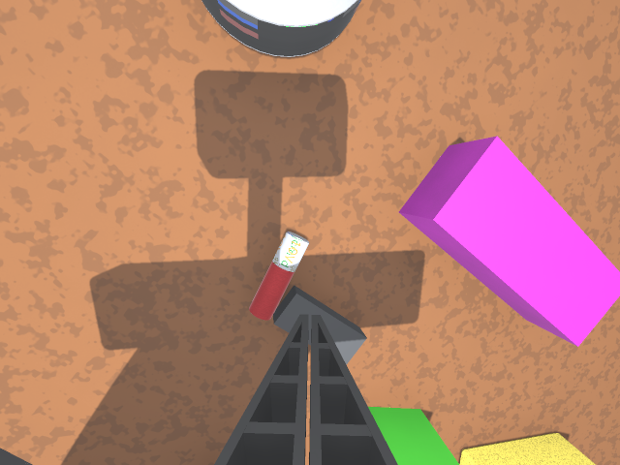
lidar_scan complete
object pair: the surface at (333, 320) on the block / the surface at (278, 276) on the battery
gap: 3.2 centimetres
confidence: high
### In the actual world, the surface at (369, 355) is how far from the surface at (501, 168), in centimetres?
I get 10 centimetres.

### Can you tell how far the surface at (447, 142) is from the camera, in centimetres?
Depth: 11.5 centimetres.

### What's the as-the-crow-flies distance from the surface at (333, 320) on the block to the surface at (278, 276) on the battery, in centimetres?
I get 3.2 centimetres.

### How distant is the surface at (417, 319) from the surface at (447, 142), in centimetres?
Straight line: 8.5 centimetres.

